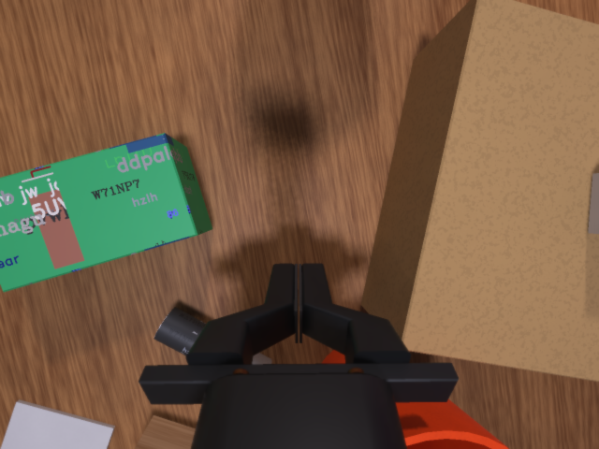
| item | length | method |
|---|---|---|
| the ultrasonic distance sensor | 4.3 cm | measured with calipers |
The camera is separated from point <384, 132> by 19.9 cm.
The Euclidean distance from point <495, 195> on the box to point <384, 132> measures 8.3 cm.
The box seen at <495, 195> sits 13.9 cm from the camera.
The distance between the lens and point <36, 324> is 18.9 cm.
